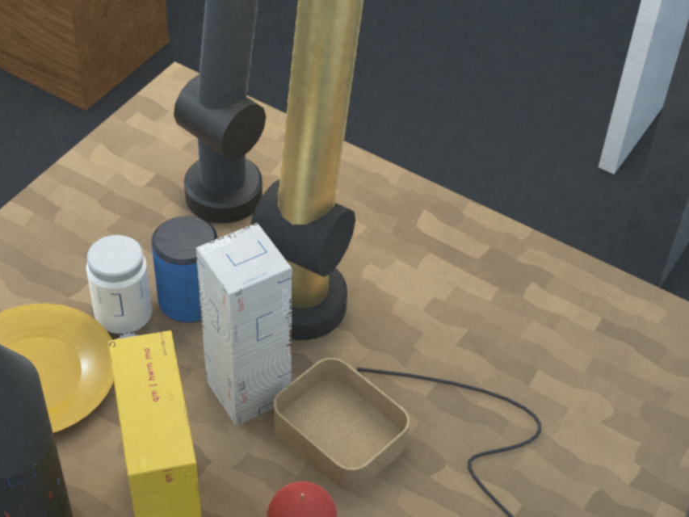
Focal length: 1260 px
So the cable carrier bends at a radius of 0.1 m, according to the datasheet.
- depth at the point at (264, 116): 1.5 m
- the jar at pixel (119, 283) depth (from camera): 1.4 m
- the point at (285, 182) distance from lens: 1.3 m
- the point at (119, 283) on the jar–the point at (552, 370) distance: 0.5 m
